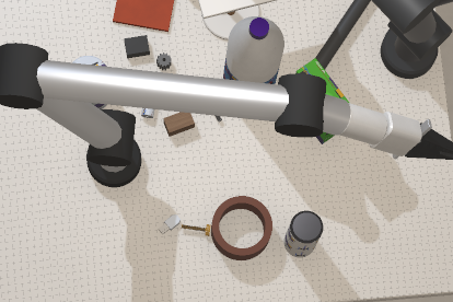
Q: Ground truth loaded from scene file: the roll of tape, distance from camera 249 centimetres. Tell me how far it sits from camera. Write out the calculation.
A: Depth ≈ 249.0 cm (from the question)
There's nothing to calculate: the depth is 249.0 cm.
